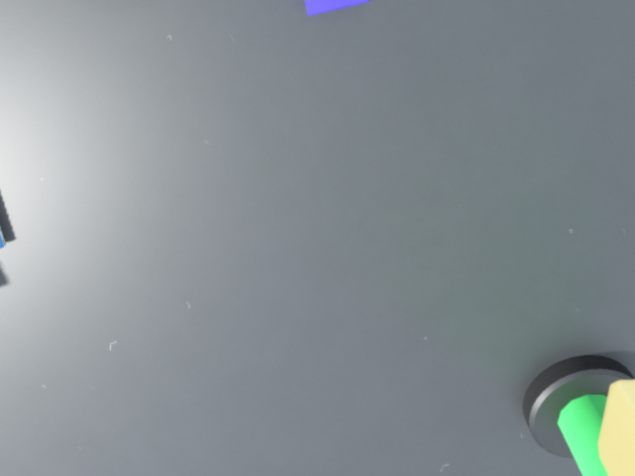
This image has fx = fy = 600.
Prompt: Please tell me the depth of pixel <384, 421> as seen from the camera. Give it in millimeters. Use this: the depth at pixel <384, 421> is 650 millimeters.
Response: 650 millimeters.

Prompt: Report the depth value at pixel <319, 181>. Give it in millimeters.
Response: 529 millimeters.

